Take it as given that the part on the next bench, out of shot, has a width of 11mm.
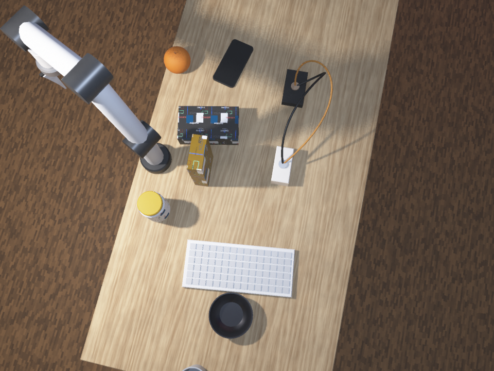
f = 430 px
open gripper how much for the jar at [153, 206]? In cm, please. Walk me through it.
Depth ≈ 113.3 cm
Endpoints: (144, 215), (162, 197)
Apparent size = sqrt((162 - 144)^2 + (215 - 197)^2) = 25 px
Actual size = depth * apparent size / focal length = 113.3 * 25 / 430 = 6.6 cm
